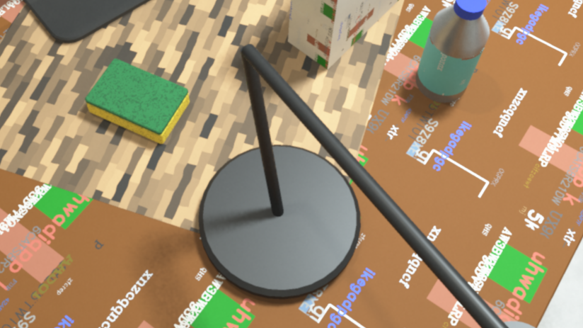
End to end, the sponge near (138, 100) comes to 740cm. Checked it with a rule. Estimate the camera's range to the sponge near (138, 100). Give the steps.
740cm can't be right, so I'll go by the picture.
Actual size ~ 10.0 cm
Edge pixels: (97, 81), (178, 118)
Size in the image = sqrt((178 - 97)**2 + (118 - 81)**2) = 89 px
Focal length ~ 750 px
Depth = focal length * actual size / size in the image = 750 * 10.0 / 89 = 84.3 cm
